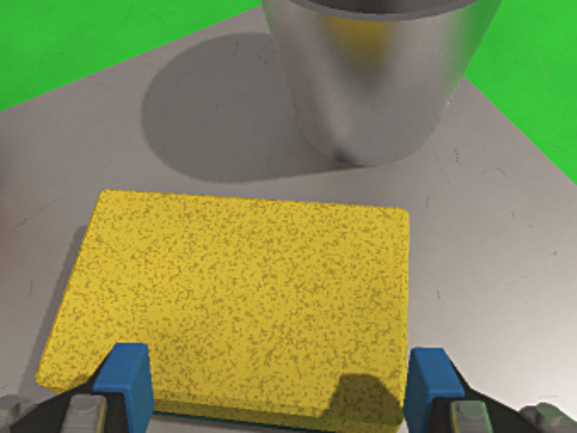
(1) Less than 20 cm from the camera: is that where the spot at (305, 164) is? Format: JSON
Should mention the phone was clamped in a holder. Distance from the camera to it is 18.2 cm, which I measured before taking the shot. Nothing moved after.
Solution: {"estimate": true}
